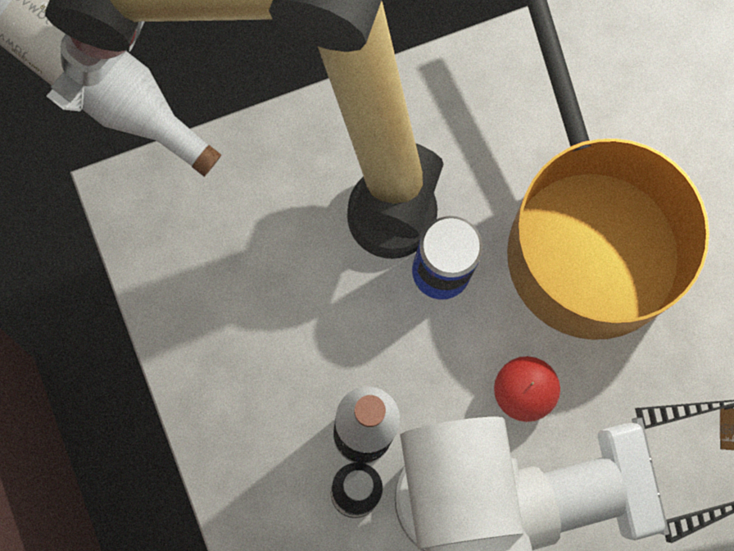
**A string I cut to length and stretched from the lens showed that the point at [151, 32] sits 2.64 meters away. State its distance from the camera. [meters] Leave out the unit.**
2.64

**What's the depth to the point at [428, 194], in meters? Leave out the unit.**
1.53

